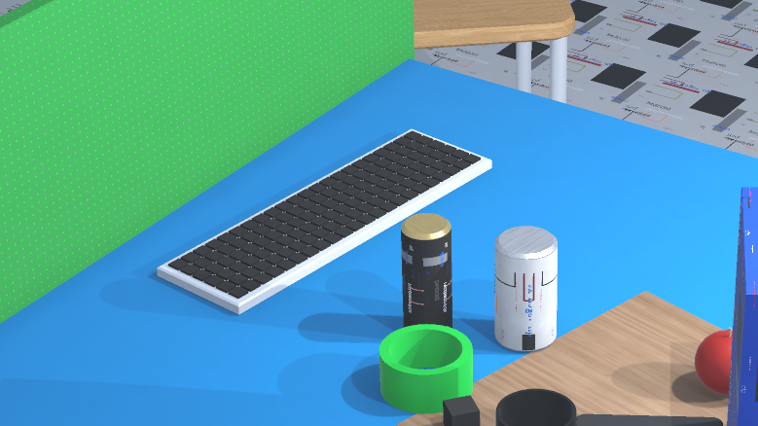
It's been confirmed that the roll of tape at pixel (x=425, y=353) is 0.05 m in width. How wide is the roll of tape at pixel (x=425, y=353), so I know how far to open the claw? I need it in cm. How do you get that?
Actual size ≈ 5.0 cm (from the question)
No estimate is needed, so the answer is 5.0 cm.
